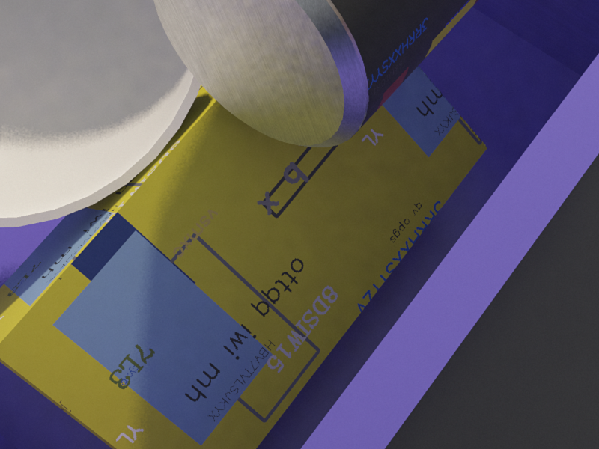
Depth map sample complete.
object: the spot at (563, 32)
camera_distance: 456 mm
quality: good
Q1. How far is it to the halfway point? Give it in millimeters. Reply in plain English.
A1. That comes to 228 mm.

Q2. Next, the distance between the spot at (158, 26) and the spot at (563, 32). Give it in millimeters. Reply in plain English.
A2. The straight-line distance between the spot at (158, 26) and the spot at (563, 32) is 214 mm.

